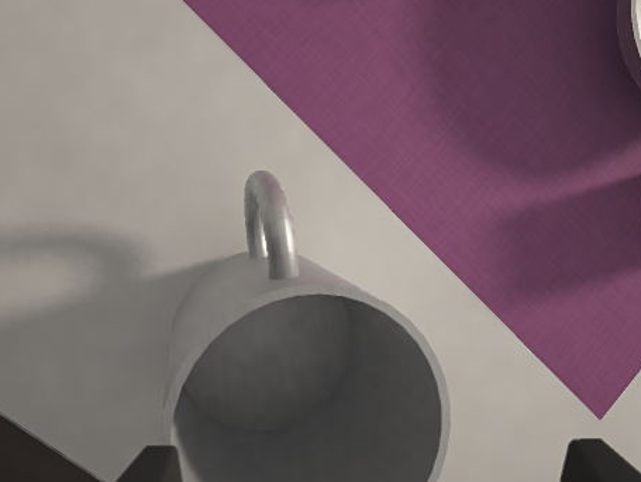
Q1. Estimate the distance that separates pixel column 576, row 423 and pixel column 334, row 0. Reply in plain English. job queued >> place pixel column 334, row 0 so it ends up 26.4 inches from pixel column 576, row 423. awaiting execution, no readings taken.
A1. The 3D distance between pixel column 576, row 423 and pixel column 334, row 0 comes to 10.3 inches.

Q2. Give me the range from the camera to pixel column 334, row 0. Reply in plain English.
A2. The camera sees pixel column 334, row 0 at a depth of 11.5 inches.

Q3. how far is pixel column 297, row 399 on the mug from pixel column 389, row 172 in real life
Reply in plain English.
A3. Pixel column 297, row 399 on the mug and pixel column 389, row 172 are 4.8 inches apart.

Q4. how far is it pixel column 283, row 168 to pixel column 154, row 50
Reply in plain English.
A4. The Euclidean distance from pixel column 283, row 168 to pixel column 154, row 50 measures 3.2 inches.

